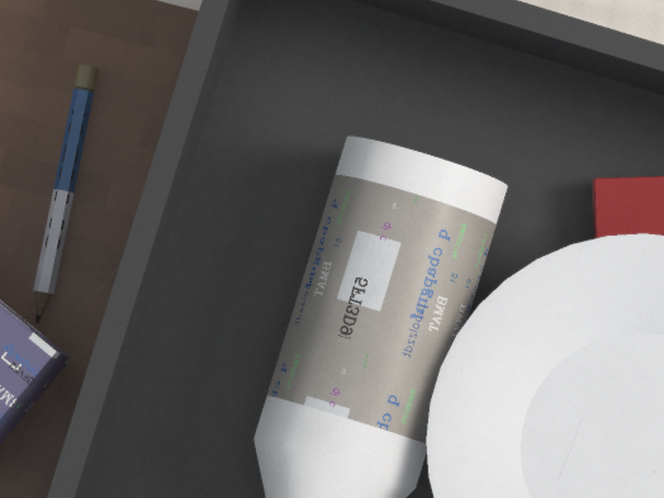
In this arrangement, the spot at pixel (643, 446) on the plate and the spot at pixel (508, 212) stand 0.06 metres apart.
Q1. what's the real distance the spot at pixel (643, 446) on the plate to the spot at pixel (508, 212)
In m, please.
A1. 0.06 metres.

